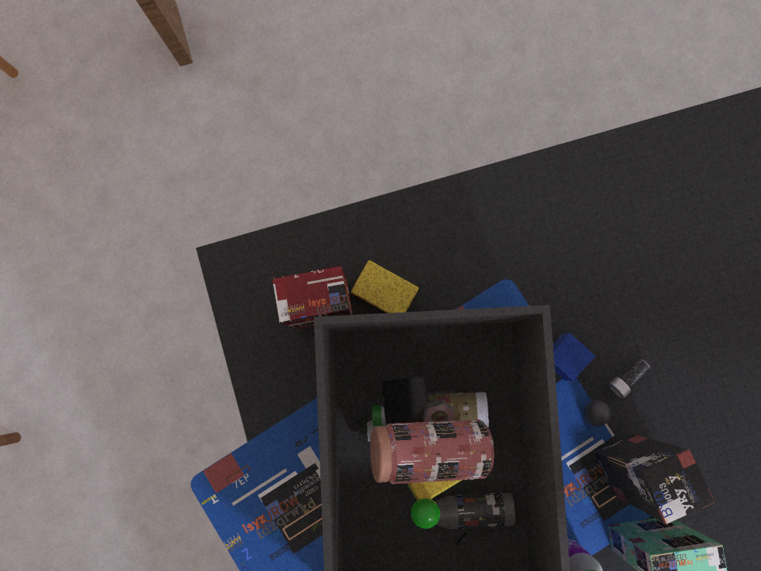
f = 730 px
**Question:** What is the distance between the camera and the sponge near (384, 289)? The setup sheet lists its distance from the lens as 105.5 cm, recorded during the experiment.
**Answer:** 105.5 cm

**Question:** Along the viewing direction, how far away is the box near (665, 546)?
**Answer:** ~90.2 cm

